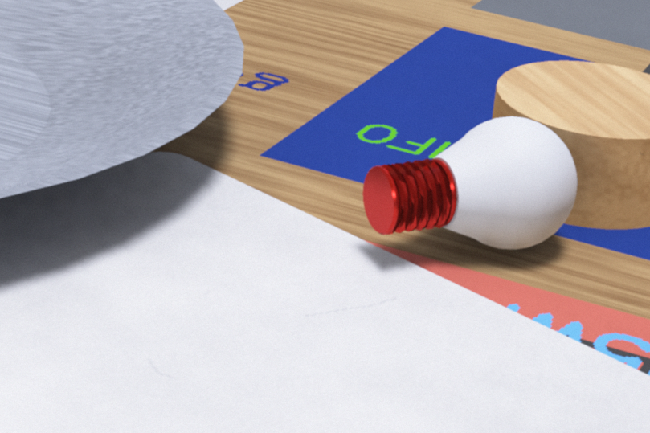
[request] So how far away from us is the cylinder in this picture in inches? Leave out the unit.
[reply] 18.1
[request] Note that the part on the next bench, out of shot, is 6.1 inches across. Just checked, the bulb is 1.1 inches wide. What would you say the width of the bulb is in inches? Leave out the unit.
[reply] 1.1
